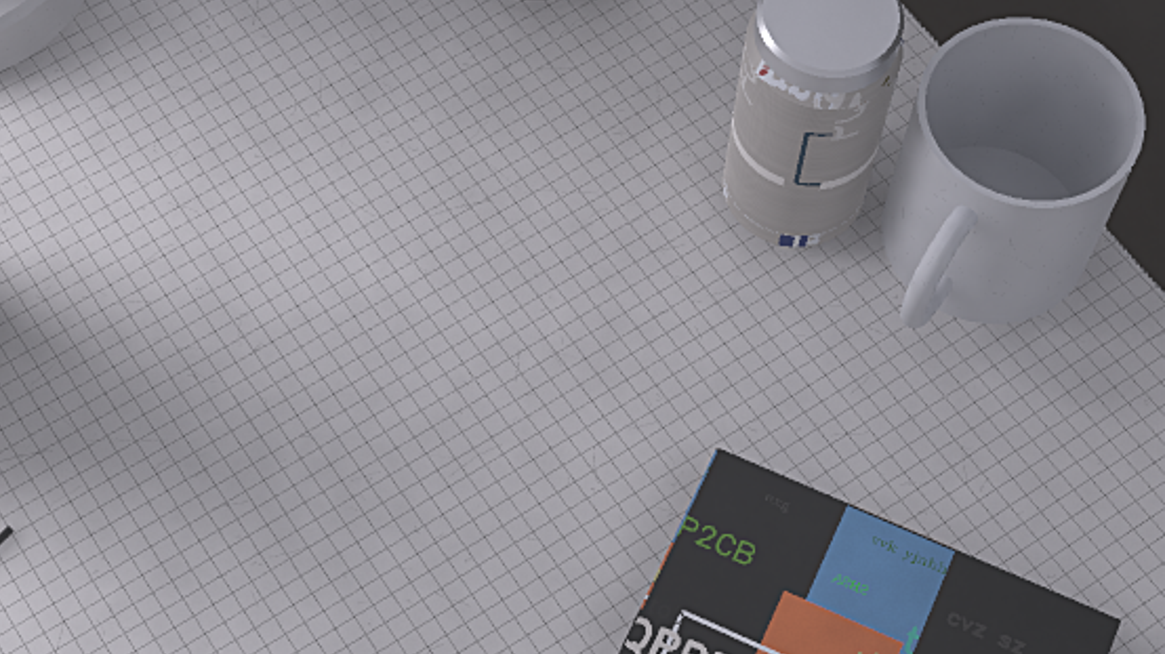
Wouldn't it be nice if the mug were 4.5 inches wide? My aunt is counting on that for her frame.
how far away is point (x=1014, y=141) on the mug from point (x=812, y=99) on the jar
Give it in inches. Close to 6 inches.
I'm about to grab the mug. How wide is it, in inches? About 3.4 inches across.
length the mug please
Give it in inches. Estimated 5 inches.
